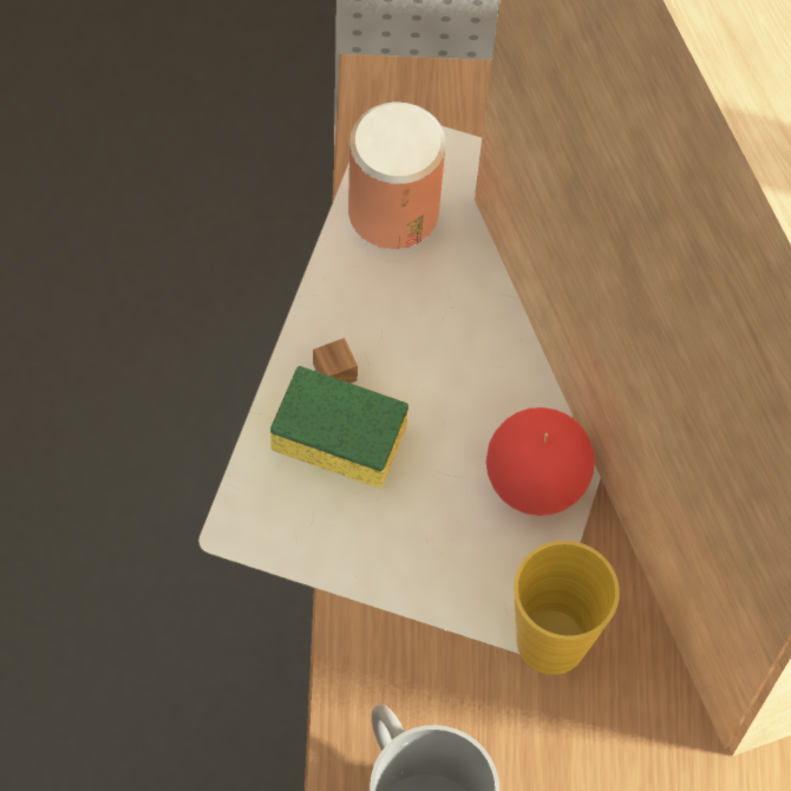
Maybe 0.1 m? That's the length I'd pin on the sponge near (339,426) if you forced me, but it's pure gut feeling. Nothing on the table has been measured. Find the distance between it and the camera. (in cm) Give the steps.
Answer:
Physical size ≈ 9.5 cm
Edge pixels: (280, 406), (397, 447)
Size in the image = √((397 - 280)² + (447 - 406)²) = 124 px
Focal length ≈ 2180 px
Depth = focal length · physical size / size in the image = 2180 · 9.5 / 124 = 167.0 cm
